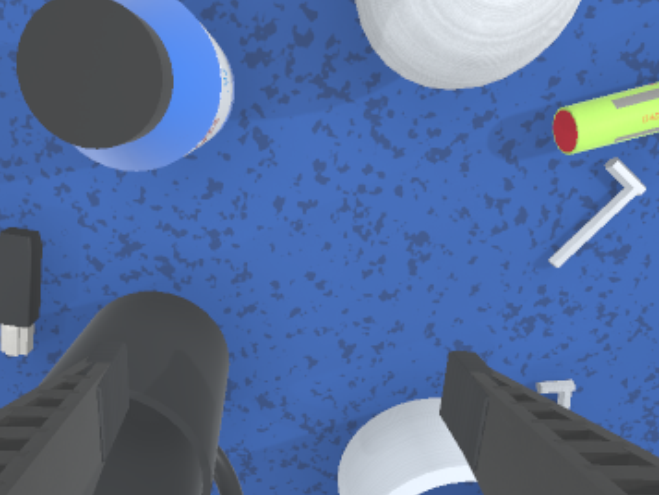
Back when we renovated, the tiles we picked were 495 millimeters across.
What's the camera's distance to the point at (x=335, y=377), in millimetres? 242 millimeters from the camera.
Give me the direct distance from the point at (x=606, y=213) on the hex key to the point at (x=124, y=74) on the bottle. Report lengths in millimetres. approx 202 millimeters
